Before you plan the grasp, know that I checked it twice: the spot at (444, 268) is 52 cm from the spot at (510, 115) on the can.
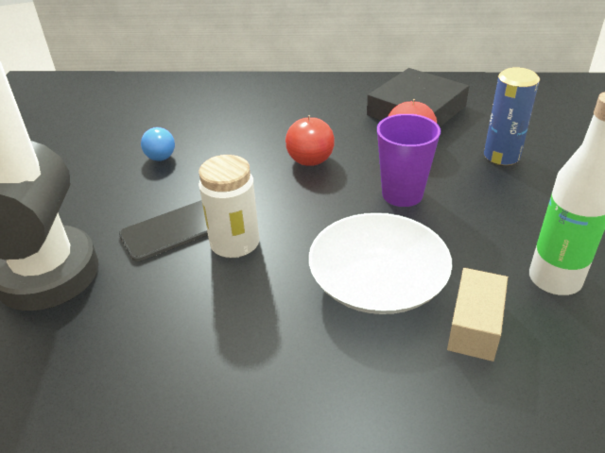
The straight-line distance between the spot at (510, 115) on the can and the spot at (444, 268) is 52 cm.
